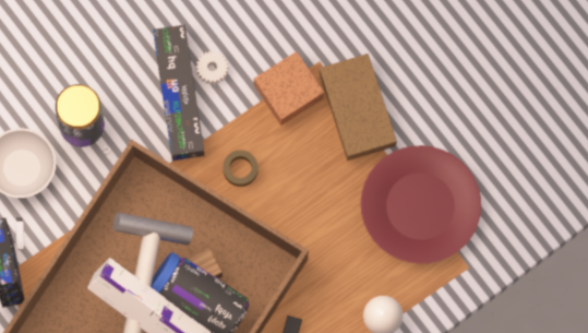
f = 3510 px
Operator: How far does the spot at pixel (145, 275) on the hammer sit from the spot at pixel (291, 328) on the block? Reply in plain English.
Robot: A straight line from the spot at pixel (291, 328) on the block to the spot at pixel (145, 275) on the hammer would be 0.24 m long.
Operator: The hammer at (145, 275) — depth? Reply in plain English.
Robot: In camera coordinates, the hammer at (145, 275) has a depth of 4.92 m.
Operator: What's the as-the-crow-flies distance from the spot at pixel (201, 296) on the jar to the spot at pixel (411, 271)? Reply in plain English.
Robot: A straight line from the spot at pixel (201, 296) on the jar to the spot at pixel (411, 271) would be 0.32 m long.
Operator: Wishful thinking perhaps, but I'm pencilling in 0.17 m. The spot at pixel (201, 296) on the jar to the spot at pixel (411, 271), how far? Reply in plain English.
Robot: Measured point to point, the spot at pixel (201, 296) on the jar and the spot at pixel (411, 271) are 0.32 m apart.
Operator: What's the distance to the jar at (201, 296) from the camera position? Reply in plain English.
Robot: Seen from the camera, the jar at (201, 296) lies at a depth of 4.93 m.
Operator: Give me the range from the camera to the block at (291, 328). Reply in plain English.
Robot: The block at (291, 328) has a depth from the camera of 5.02 m.
